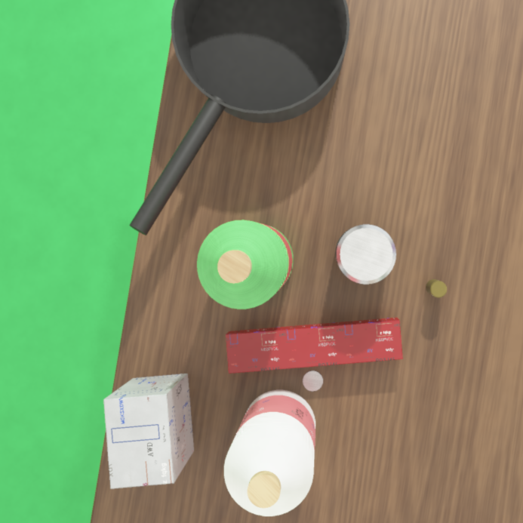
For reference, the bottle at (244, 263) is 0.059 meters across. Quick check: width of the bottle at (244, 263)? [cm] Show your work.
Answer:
Physical size: about 5.9 cm (your figure)
Answer: 5.9 cm
